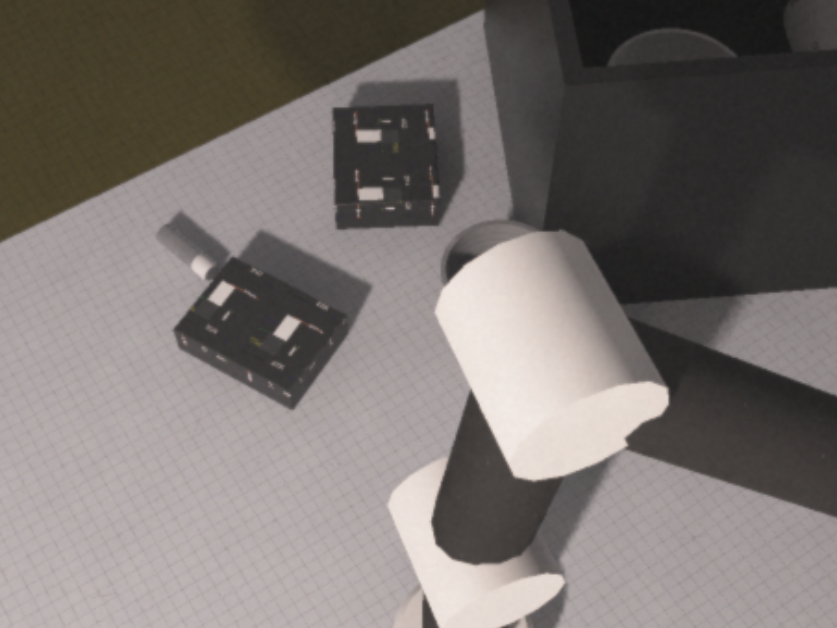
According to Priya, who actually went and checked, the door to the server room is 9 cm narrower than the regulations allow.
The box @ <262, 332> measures 9.4 cm across.
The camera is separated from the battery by 85.2 cm.
